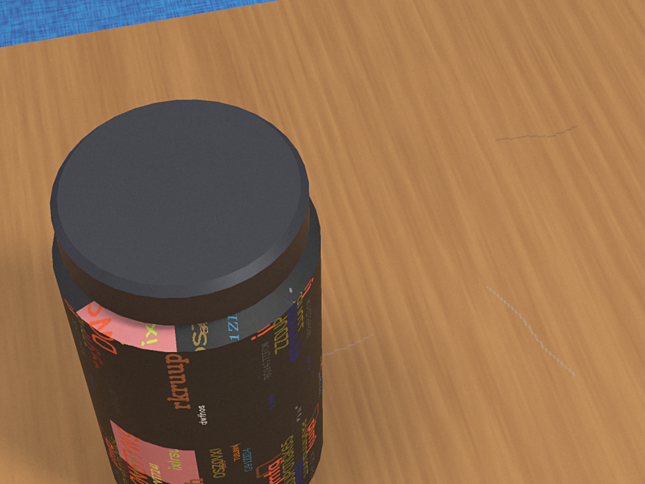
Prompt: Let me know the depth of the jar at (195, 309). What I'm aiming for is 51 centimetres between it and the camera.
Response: 28.5 centimetres

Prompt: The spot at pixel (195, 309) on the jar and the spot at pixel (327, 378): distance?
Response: 13.5 centimetres

